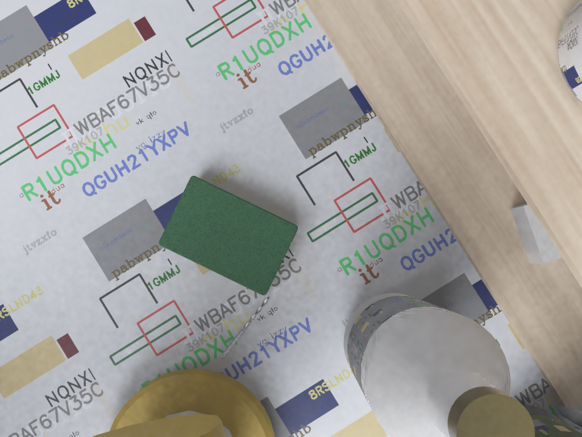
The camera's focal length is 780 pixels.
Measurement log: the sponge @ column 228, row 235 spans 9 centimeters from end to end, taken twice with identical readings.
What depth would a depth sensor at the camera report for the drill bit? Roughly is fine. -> Approx. 62 centimeters
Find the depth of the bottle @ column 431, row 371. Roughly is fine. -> Approx. 38 centimeters
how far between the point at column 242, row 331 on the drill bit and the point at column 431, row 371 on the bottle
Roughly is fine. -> Approx. 26 centimeters
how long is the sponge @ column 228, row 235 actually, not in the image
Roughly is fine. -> 9 centimeters
